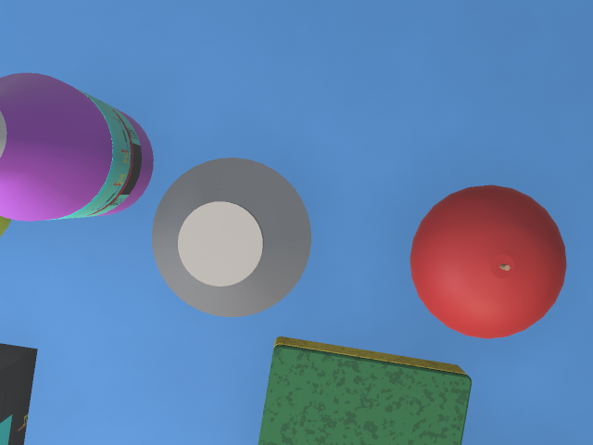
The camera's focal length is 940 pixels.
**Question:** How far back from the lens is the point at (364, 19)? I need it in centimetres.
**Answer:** 51.8

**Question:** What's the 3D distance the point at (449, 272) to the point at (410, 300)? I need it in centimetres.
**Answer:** 7

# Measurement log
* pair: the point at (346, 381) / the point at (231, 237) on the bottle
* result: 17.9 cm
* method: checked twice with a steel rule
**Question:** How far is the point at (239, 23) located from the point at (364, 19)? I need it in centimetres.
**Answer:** 6.9

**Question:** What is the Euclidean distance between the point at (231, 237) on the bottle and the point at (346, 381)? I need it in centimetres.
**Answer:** 17.9

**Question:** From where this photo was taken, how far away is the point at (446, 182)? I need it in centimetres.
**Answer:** 52

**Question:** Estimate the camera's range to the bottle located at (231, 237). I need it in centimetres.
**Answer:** 33.3

